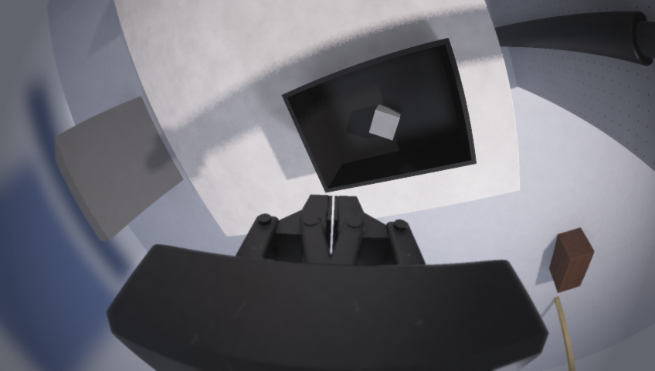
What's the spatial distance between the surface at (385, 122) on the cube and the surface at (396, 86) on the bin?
56 mm
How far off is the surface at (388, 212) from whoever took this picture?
417 mm
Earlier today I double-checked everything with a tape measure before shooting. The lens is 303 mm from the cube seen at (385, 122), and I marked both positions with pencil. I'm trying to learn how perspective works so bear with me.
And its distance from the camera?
303 mm
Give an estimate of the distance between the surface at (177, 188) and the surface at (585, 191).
3082 mm
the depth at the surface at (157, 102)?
461 mm
